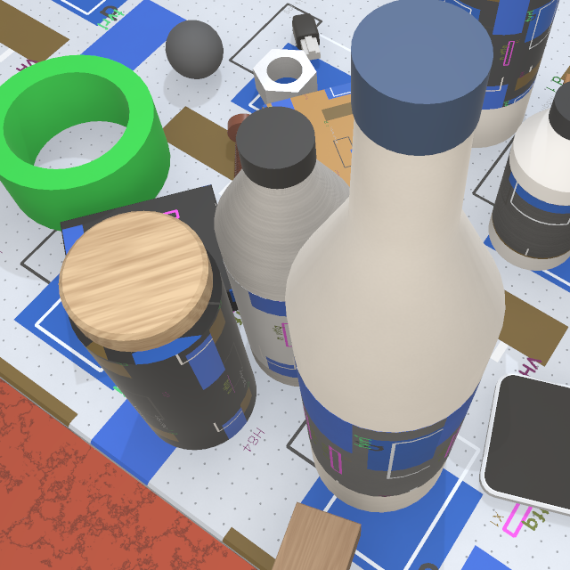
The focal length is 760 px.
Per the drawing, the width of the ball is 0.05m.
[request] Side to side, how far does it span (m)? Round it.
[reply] 0.05m.
